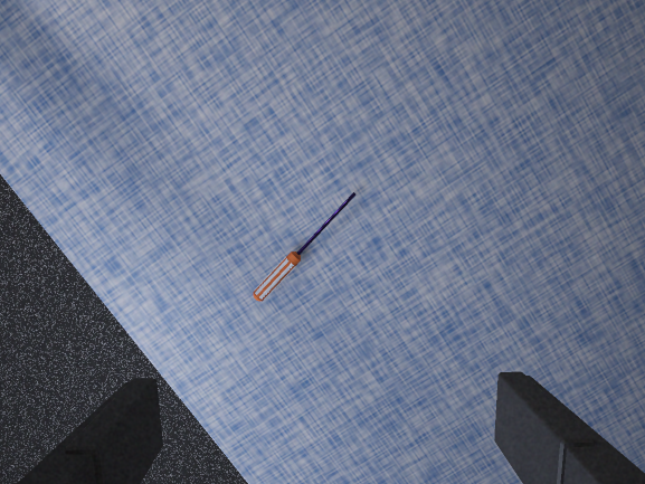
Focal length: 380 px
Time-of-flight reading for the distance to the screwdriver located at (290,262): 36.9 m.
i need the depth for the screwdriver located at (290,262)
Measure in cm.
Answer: That 36.9 m doesn't fit this picture. I'd estimate 36.9 centimetres.
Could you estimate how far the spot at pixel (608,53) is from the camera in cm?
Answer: Approximately 35.8 centimetres
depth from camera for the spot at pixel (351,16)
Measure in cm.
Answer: Approximately 35 centimetres
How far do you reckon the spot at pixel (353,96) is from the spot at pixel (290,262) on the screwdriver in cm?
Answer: Approximately 16.6 centimetres
